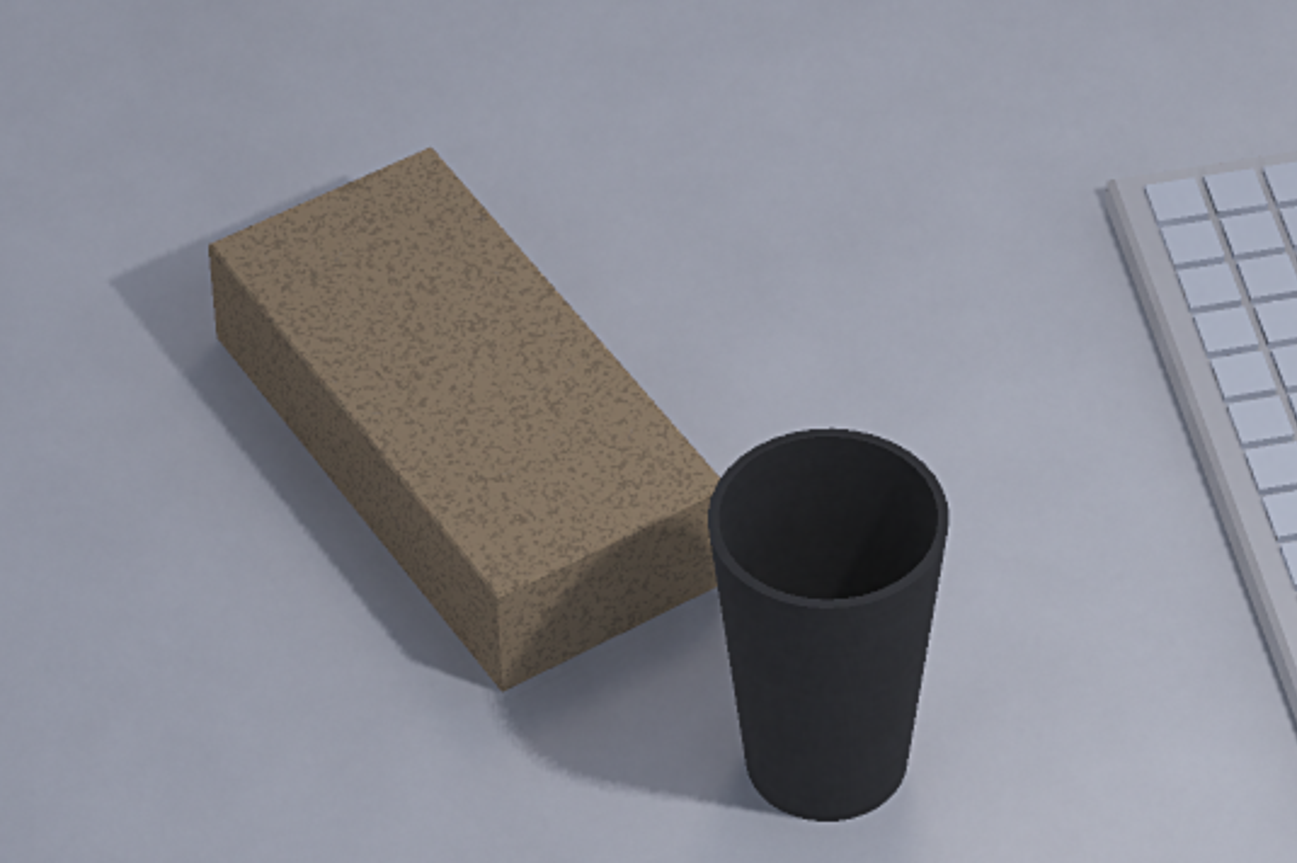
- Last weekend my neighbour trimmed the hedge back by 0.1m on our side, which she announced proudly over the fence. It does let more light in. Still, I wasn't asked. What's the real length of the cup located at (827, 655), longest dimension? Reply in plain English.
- 0.11m.
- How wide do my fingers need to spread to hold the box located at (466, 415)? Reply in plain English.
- Around 0.09m across.
